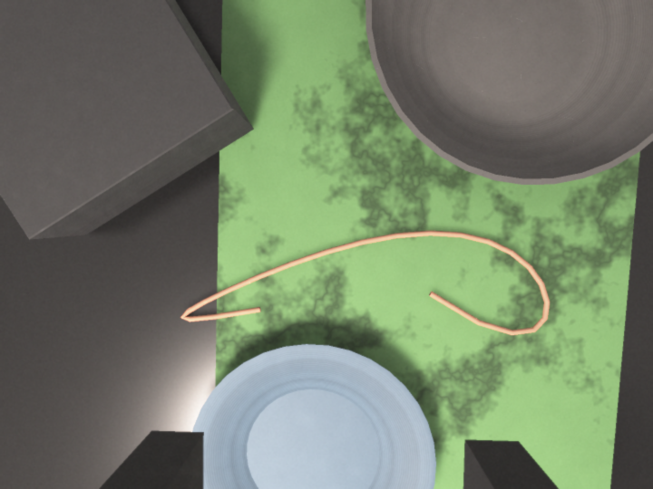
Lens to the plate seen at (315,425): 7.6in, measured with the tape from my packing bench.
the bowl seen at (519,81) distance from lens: 7.1in.
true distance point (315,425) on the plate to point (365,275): 2.8in.
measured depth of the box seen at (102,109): 6in.
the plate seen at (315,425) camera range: 7.6in.
